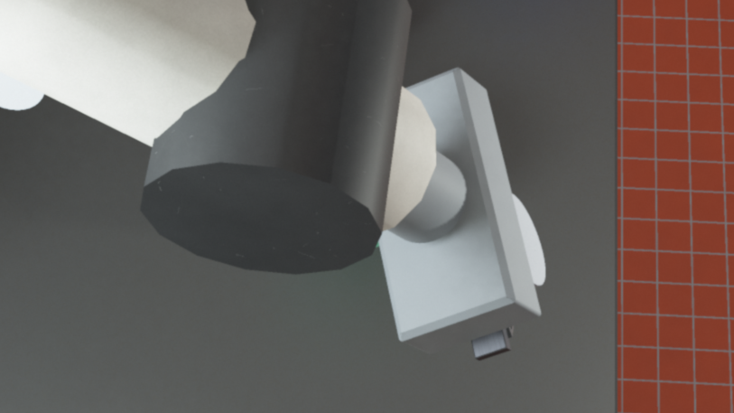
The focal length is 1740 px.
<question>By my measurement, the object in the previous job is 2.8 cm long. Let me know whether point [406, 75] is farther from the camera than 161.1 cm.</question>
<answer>No.</answer>
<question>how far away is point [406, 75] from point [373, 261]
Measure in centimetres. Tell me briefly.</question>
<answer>It's about 14.6 cm.</answer>
